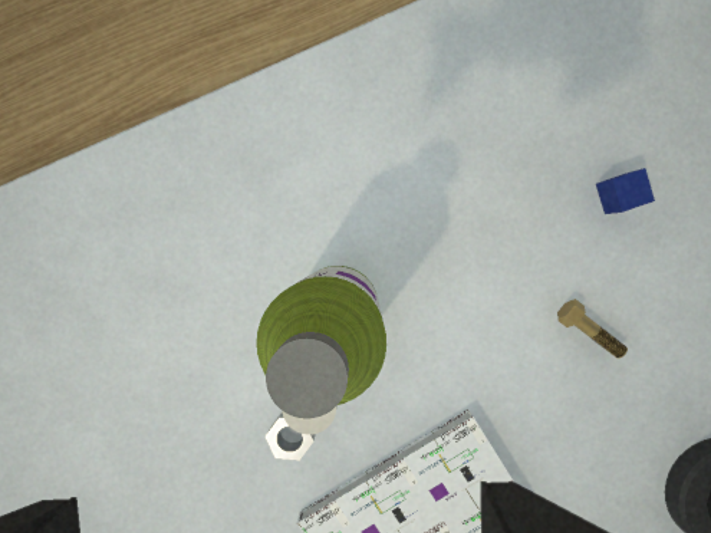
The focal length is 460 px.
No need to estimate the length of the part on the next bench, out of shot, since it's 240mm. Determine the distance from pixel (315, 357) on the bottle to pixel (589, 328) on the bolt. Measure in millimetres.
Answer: 263 mm
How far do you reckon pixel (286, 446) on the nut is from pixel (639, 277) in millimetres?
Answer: 308 mm
